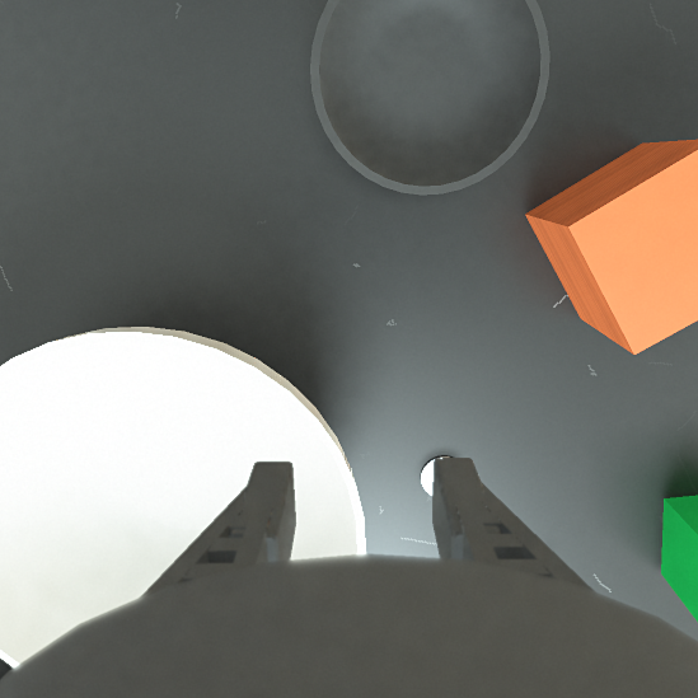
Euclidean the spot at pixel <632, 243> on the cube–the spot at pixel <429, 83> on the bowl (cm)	9.2
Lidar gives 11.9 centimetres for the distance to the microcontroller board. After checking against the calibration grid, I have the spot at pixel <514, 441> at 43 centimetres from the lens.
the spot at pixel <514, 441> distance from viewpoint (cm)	43
